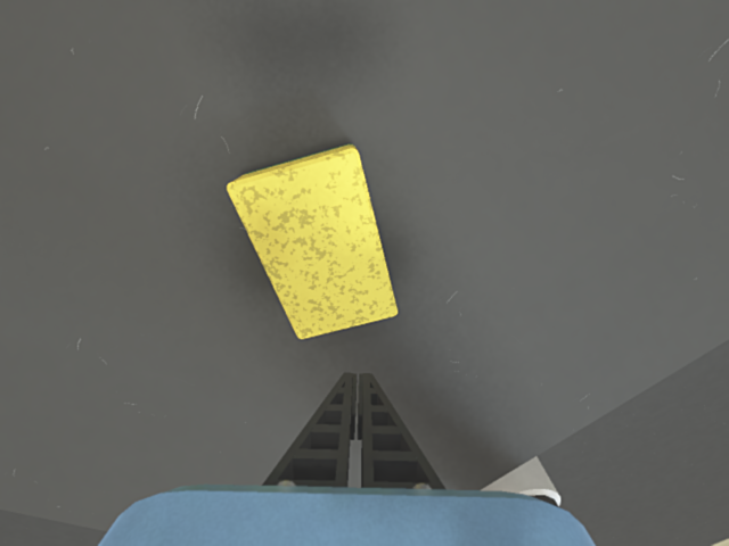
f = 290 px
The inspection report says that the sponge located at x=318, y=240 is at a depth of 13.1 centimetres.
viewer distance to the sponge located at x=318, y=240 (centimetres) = 13.1
